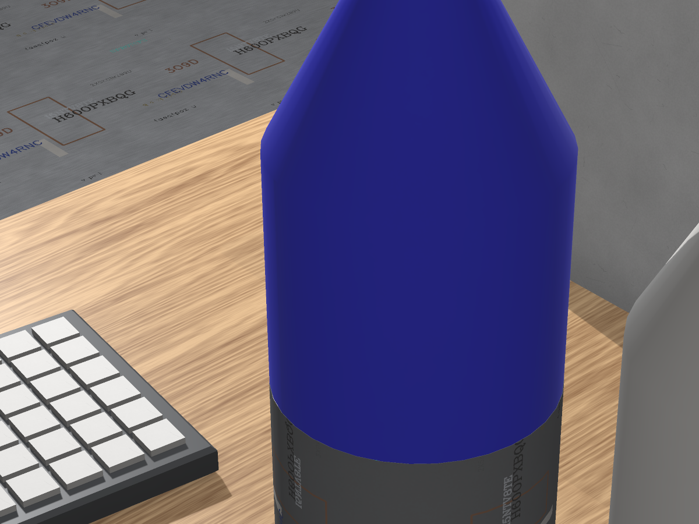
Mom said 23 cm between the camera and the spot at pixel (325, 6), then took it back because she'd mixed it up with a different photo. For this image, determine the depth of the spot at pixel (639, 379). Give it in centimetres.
41.2 cm, roughly.
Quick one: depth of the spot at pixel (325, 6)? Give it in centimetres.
I'd estimate 331.9 cm.
